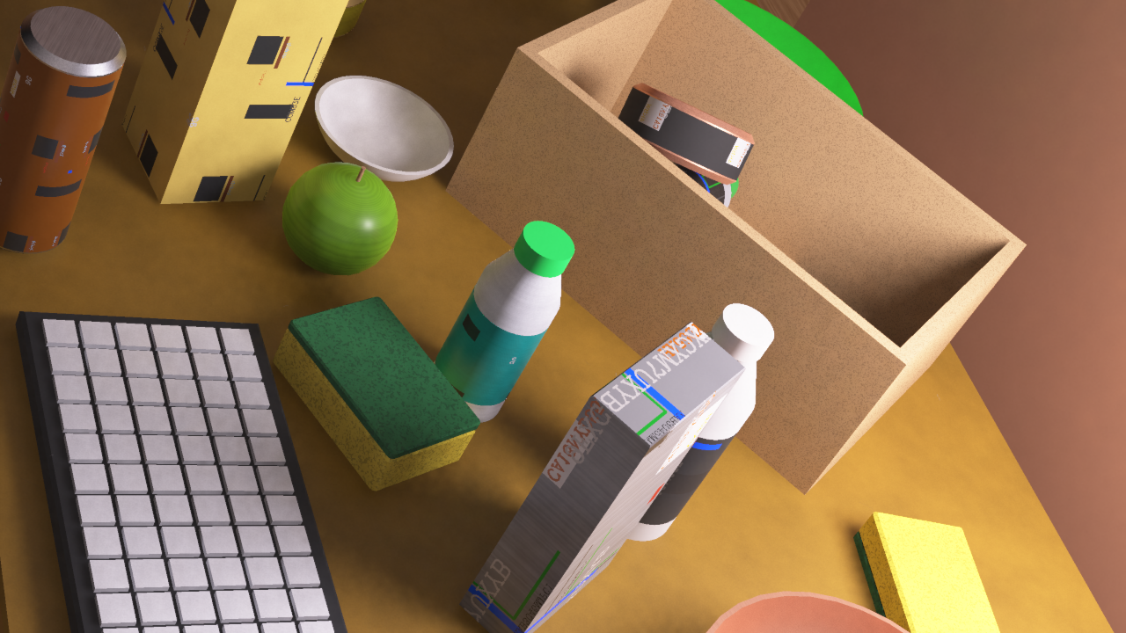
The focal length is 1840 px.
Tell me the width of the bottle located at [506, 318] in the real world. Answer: 45 millimetres.
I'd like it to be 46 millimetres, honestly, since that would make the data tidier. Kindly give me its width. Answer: 45 millimetres.
